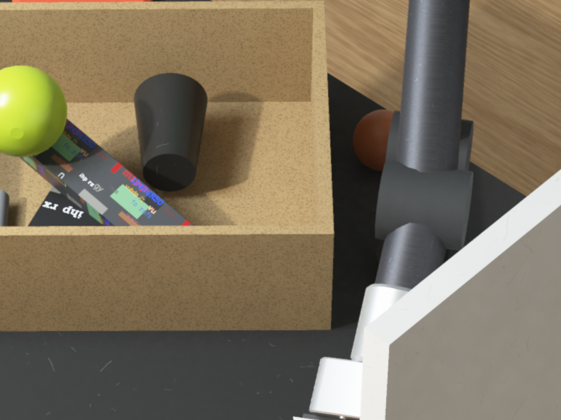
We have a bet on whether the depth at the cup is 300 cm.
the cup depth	240 cm
